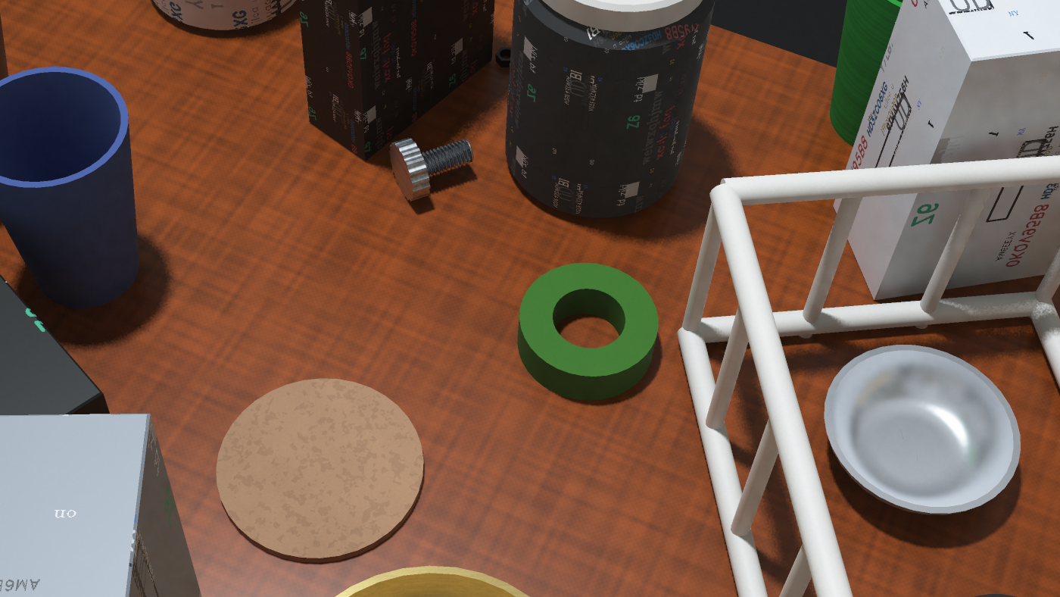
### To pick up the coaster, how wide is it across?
about 0.085 m

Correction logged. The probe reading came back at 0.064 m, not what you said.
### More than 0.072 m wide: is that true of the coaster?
nope

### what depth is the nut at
about 0.581 m

